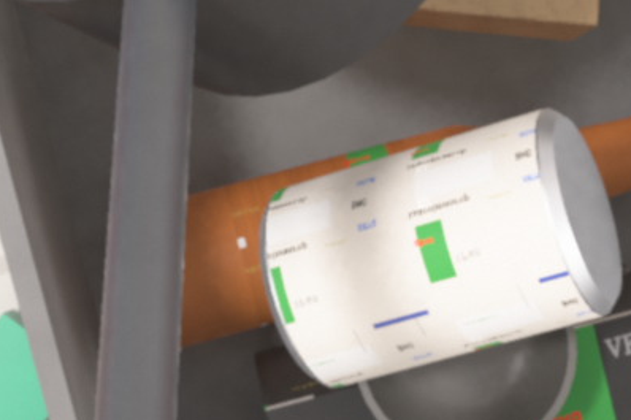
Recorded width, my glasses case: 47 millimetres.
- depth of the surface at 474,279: 790 millimetres
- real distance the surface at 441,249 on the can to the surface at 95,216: 247 millimetres
